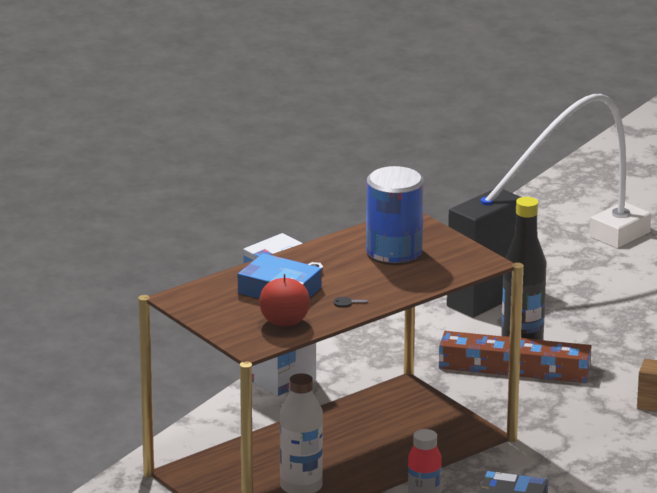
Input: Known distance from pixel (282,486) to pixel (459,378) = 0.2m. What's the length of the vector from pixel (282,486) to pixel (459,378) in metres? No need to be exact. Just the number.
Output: 0.2
